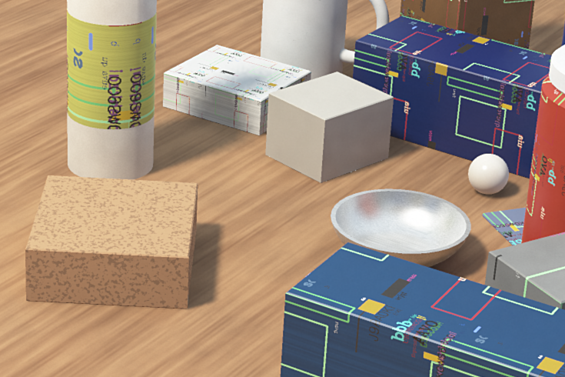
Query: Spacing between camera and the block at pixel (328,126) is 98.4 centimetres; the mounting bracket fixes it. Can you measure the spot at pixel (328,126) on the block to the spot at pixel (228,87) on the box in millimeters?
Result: 98 mm
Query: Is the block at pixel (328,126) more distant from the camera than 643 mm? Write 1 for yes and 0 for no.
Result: 1
